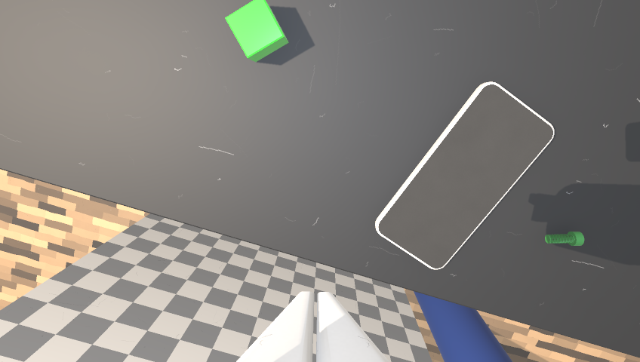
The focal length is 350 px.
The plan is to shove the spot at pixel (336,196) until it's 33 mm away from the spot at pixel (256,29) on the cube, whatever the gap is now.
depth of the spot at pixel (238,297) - 790 mm.
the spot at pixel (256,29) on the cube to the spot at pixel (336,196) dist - 147 mm.
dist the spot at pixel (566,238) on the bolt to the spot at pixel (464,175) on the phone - 107 mm.
